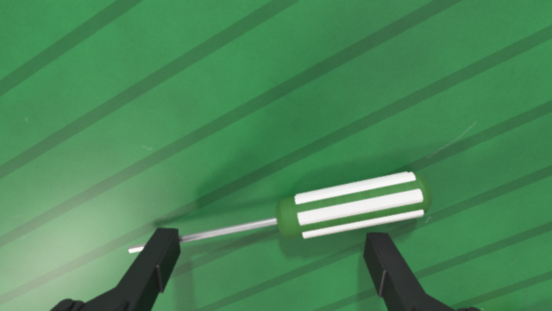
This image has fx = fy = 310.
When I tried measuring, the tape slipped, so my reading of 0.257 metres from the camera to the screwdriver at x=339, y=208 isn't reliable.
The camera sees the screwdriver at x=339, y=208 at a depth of 0.128 metres.
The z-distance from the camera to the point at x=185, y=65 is 0.129 metres.
